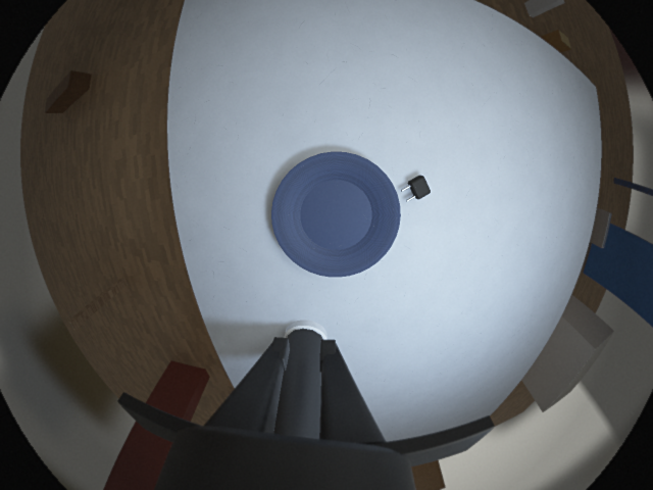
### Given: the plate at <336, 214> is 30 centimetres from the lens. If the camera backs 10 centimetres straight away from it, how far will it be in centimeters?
40

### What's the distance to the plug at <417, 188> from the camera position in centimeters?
27.4

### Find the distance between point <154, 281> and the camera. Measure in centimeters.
104.9

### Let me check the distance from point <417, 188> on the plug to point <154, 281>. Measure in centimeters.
142.7

